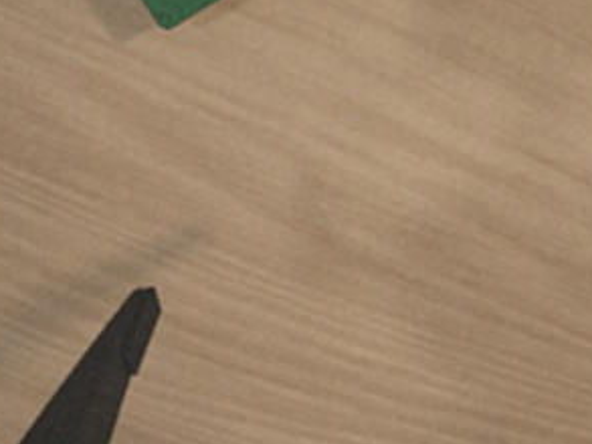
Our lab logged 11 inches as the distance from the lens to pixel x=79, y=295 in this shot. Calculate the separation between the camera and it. 11 inches
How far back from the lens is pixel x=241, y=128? about 8.8 inches
